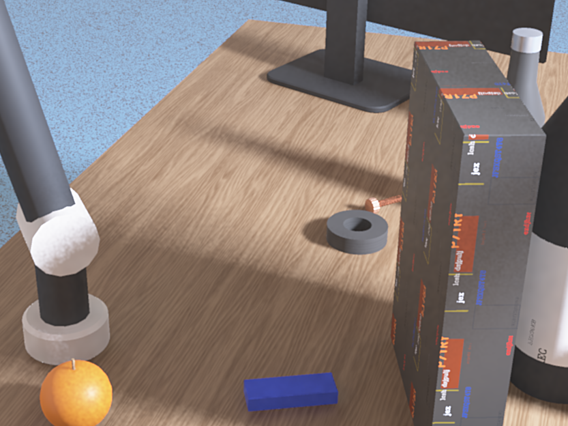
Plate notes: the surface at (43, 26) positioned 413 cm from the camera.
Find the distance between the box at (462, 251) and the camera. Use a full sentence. The distance from the camera to the box at (462, 251) is 65.6 cm.
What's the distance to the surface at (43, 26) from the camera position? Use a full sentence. The z-distance from the camera to the surface at (43, 26) is 413 cm.
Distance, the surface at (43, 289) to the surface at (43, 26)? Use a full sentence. In the real scene, the surface at (43, 289) and the surface at (43, 26) are separated by 349.5 cm, point to point.
